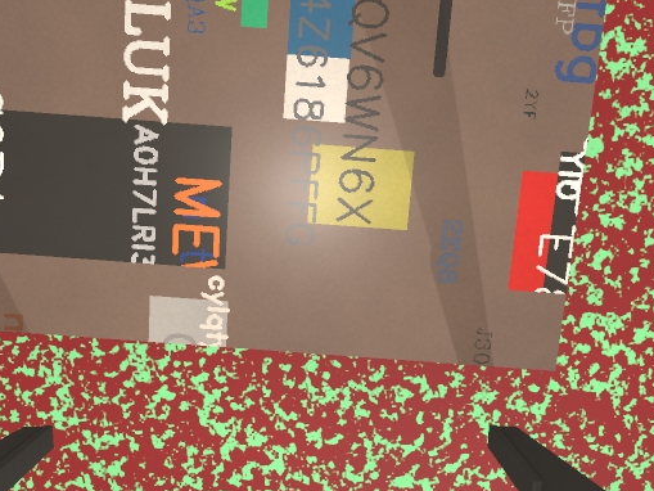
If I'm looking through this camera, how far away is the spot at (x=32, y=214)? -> It's about 96 mm away.
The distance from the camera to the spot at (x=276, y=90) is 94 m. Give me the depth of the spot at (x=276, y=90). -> About 94 mm, going by the photo. Is 94 m a typo?
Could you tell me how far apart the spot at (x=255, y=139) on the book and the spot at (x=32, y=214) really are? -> Just about 56 mm.
